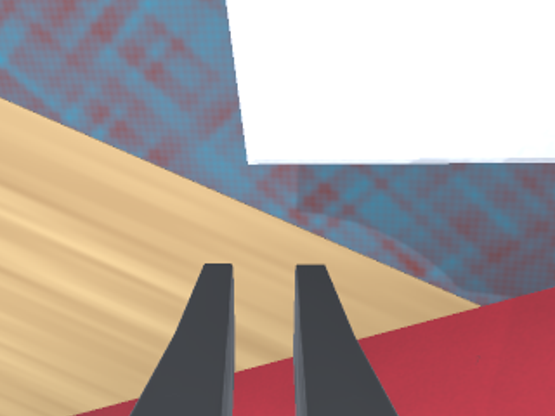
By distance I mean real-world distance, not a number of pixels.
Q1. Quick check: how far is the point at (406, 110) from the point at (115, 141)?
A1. 66 millimetres.

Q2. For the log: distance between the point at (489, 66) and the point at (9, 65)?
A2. 85 millimetres.

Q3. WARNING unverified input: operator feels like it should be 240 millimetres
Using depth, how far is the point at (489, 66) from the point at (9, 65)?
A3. 85 millimetres.

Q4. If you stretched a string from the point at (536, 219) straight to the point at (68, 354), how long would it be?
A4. 99 millimetres.

